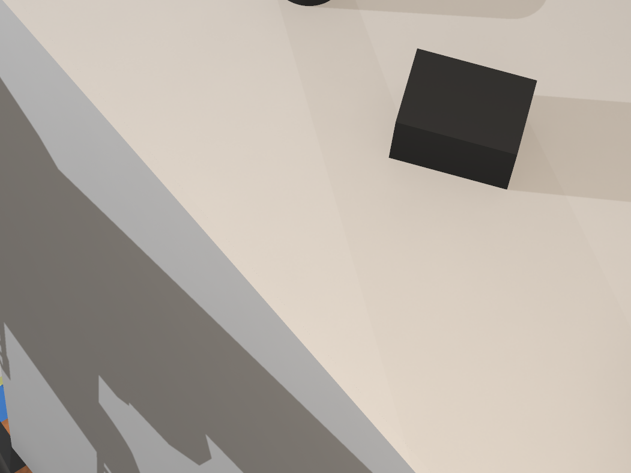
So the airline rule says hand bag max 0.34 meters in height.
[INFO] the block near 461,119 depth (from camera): 0.83 meters.
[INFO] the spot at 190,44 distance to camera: 0.87 meters.
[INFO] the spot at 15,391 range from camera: 1.26 meters.
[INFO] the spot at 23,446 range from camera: 1.33 meters.
